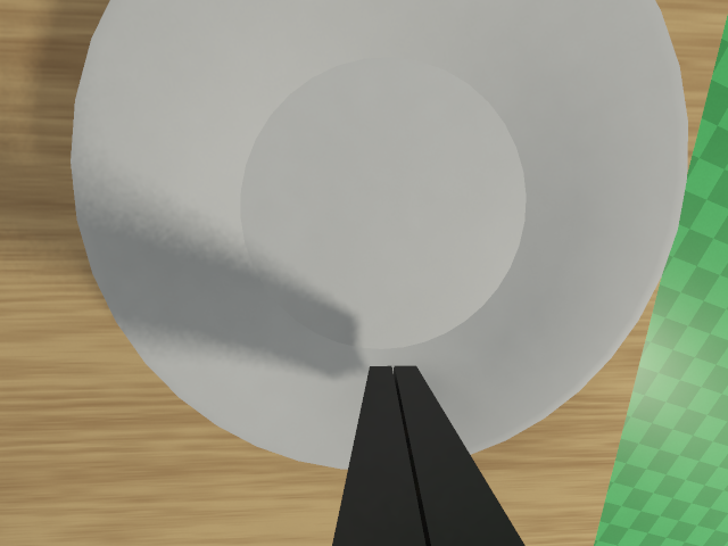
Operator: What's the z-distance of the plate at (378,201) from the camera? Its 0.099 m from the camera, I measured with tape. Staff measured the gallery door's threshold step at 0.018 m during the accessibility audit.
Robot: 0.099 m
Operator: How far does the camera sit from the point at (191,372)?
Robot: 0.094 m
